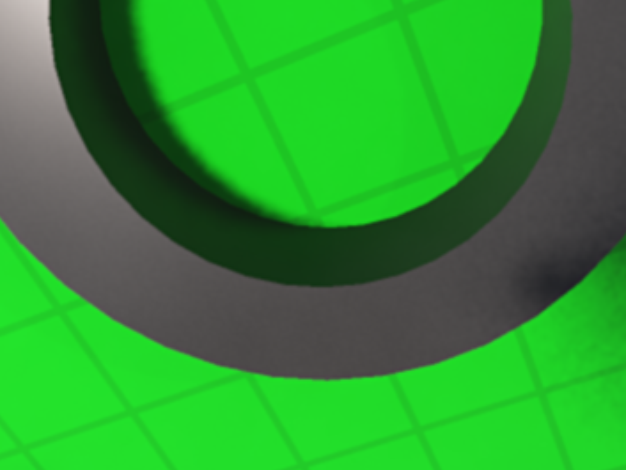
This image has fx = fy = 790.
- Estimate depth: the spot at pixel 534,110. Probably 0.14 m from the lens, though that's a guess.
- The camera is 0.133 m from the spot at pixel 534,110.
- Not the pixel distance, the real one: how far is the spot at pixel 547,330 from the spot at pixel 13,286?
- ~0.112 m
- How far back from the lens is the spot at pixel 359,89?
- The depth is 0.145 m.
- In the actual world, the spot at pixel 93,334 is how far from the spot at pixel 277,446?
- Looks like 0.049 m.
